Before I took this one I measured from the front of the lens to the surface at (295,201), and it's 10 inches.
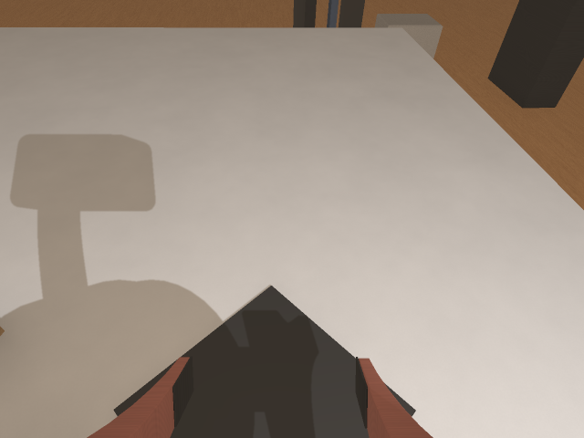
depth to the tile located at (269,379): 6.4 inches.
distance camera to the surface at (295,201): 10 inches.
